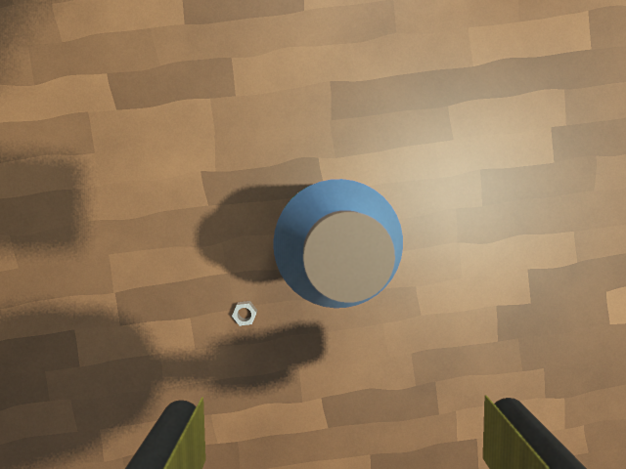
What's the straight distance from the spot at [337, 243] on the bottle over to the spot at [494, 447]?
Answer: Just about 7.9 cm.
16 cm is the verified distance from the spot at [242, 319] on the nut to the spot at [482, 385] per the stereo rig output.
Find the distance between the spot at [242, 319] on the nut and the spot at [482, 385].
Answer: 16 cm, as you mentioned.
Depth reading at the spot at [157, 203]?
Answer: That's 26 cm.
